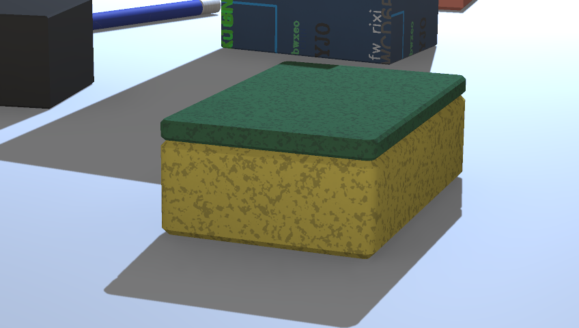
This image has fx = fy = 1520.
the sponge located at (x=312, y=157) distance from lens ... 42.8 cm.
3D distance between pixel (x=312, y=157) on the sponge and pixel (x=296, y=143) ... 0.6 cm.
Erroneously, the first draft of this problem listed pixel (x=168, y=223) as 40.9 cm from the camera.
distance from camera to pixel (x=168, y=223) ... 44.8 cm.
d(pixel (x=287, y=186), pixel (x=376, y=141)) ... 3 cm.
